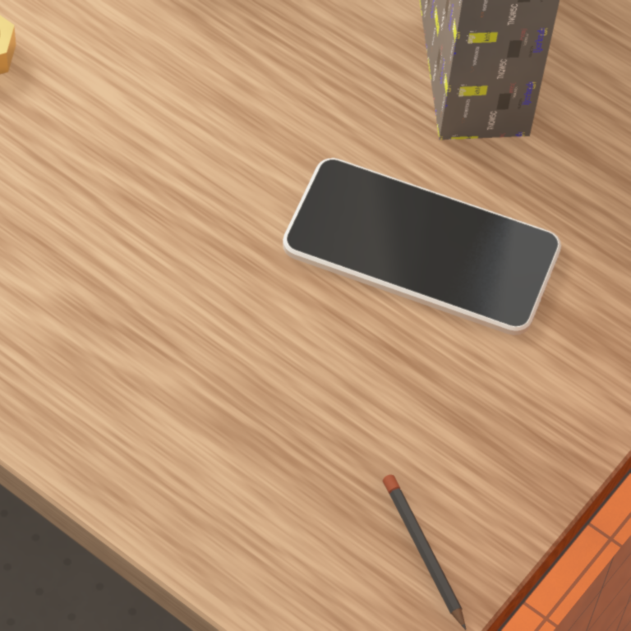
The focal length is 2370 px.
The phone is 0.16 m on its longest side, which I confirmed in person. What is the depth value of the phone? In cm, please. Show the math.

Real size: about 16.0 cm (as stated)
Edge pixels: (300, 202), (545, 288)
Size in the image = sqrt((545 - 300)^2 + (288 - 202)^2) = 260 px
Depth = focal length * real size / size in the image = 2370 * 16.0 / 260 = 145.8 cm
